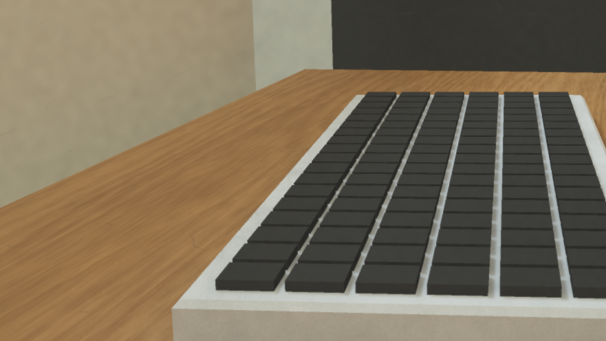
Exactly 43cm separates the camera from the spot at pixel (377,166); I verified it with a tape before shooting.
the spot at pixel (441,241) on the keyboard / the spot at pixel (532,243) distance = 3cm
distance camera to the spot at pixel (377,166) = 43cm
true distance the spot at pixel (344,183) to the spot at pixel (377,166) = 2cm
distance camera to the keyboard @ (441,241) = 33cm
